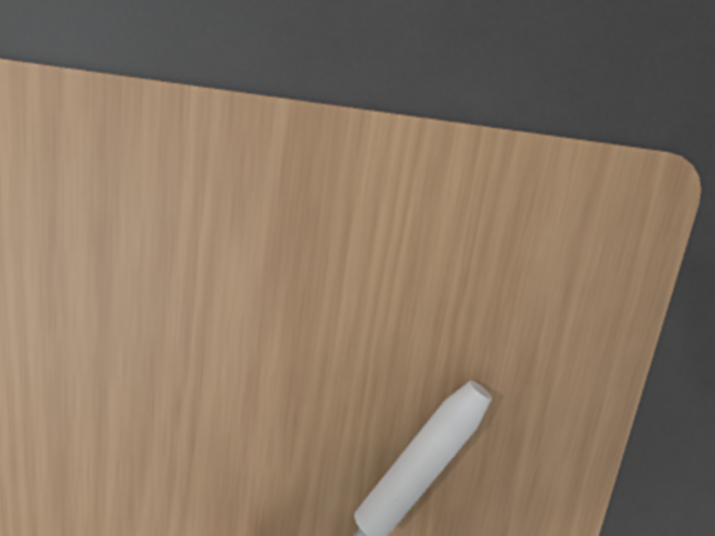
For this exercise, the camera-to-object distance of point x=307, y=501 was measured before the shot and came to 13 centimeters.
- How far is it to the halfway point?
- 6.5 centimeters
